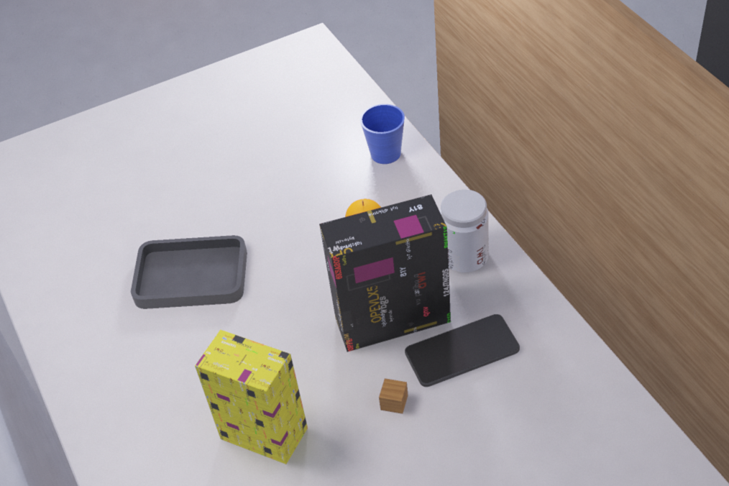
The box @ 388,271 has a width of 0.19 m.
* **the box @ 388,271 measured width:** 0.19 m
